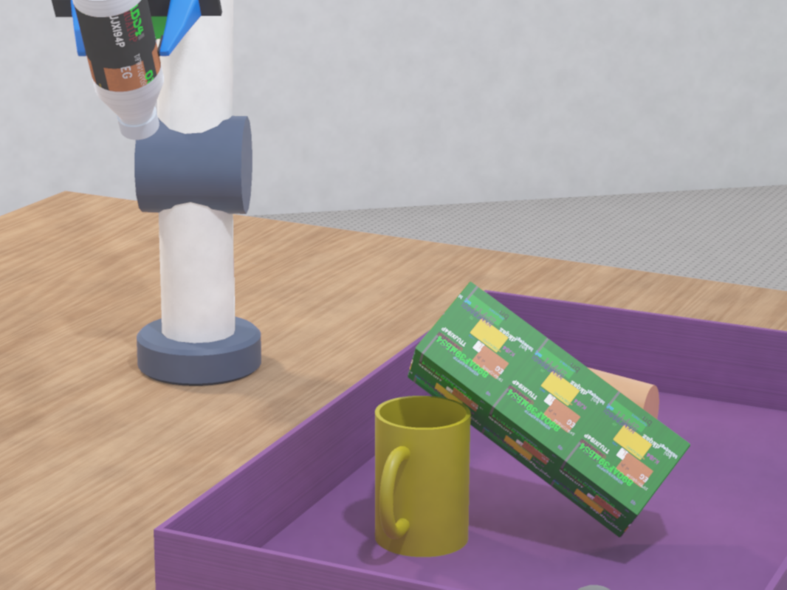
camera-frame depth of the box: 1.49 metres
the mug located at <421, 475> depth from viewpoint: 1.49 metres
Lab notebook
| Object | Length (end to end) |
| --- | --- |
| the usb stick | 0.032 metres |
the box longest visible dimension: 0.2 metres
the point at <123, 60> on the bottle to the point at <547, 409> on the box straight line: 0.4 metres
